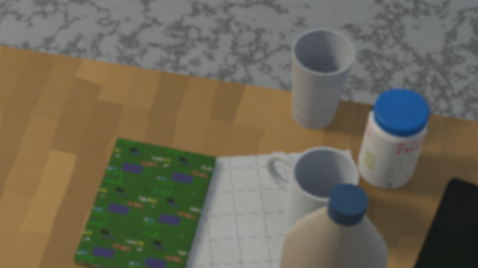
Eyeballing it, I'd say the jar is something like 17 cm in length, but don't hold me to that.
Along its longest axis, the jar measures 11.7 cm.
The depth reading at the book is 112.1 cm.
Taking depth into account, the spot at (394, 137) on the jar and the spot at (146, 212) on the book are 28.6 cm apart.
